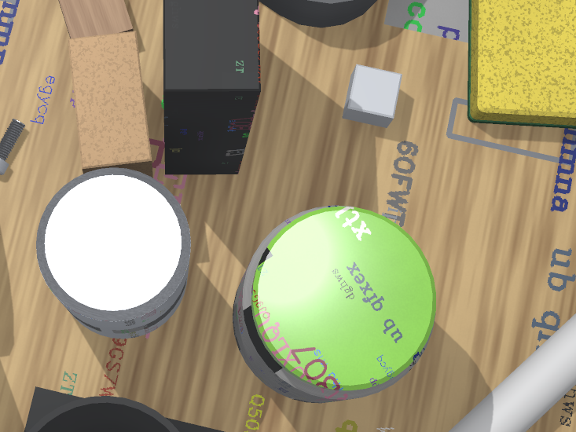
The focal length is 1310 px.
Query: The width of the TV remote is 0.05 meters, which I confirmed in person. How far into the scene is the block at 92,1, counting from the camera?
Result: Around 0.686 meters
